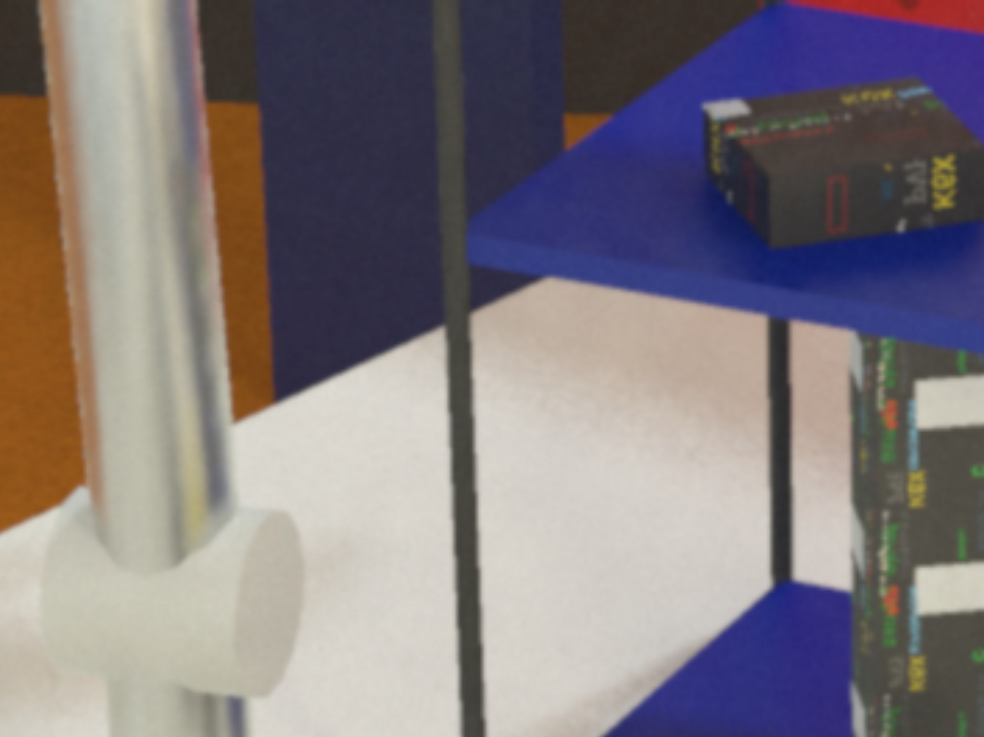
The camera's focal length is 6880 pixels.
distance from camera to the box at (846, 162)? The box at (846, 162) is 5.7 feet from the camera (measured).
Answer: 5.7 feet.
